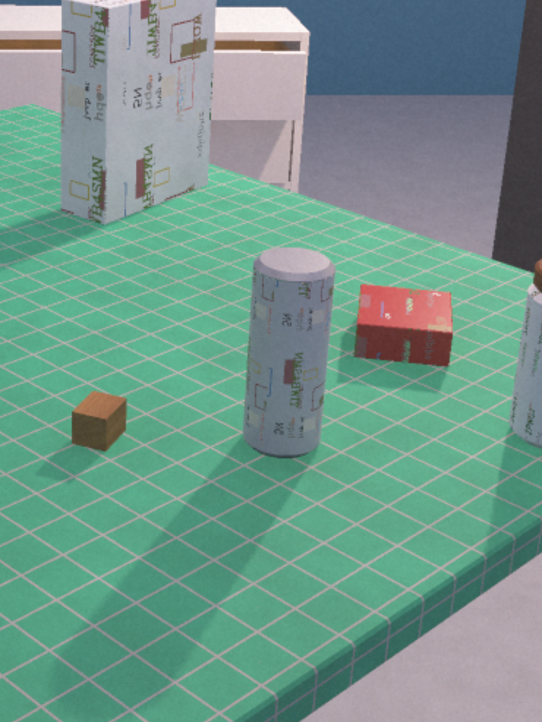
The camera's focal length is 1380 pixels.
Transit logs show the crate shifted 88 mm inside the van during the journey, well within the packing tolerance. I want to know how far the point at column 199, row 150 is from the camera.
about 1402 mm
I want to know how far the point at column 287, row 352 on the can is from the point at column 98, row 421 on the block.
about 135 mm
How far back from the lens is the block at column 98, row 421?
about 915 mm
